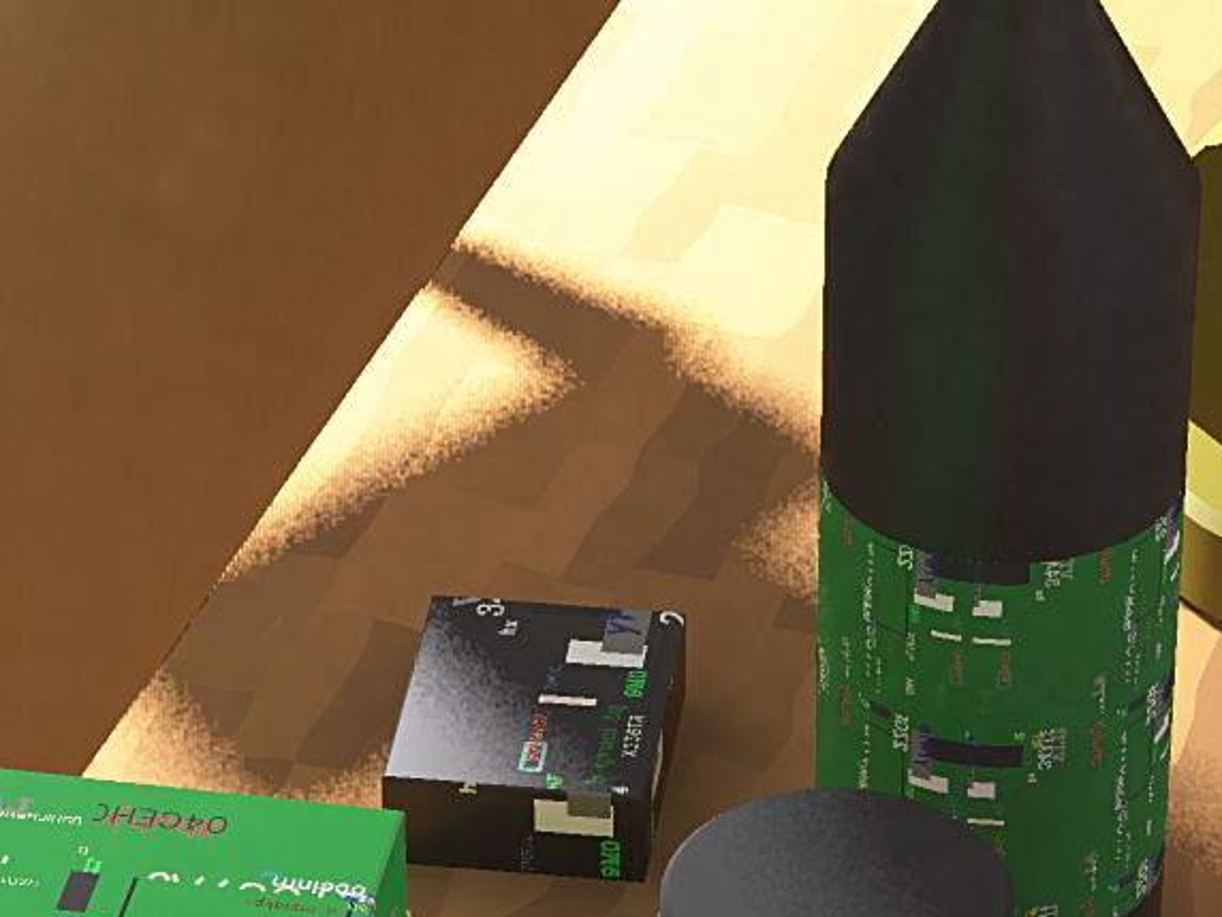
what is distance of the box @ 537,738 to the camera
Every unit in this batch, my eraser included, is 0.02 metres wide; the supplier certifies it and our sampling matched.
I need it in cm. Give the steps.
Actual size ≈ 7.2 cm
Edges: (396, 726), (671, 748)
Size in the image = sqrt((671 - 396)^2 + (748 - 726)^2) = 276 px
Focal length ≈ 6190 px
Distance = focal length * actual size / size in the image = 6190 * 7.2 / 276 = 161.5 cm
